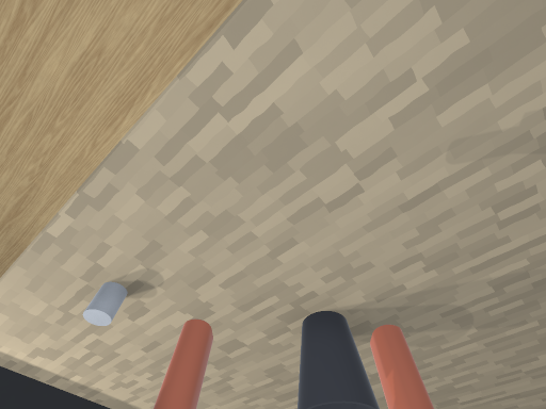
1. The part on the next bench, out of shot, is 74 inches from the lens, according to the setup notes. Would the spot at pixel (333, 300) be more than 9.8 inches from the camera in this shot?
yes
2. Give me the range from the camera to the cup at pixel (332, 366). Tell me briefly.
That's 10 inches.
